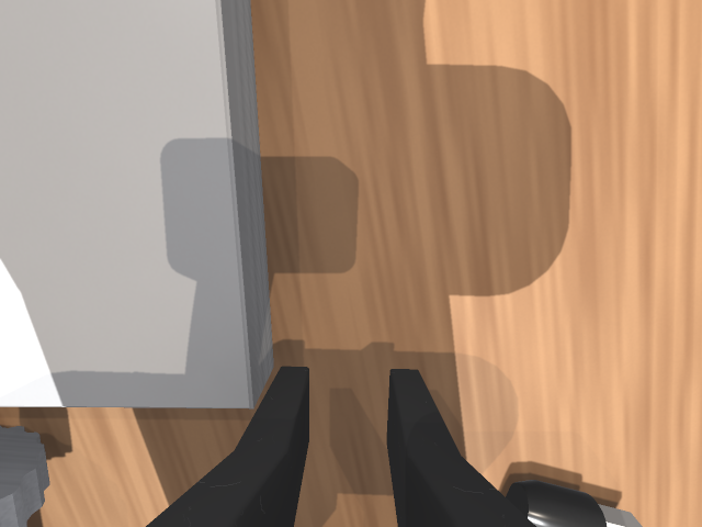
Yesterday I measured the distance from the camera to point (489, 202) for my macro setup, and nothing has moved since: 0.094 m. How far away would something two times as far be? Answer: 0.188 m
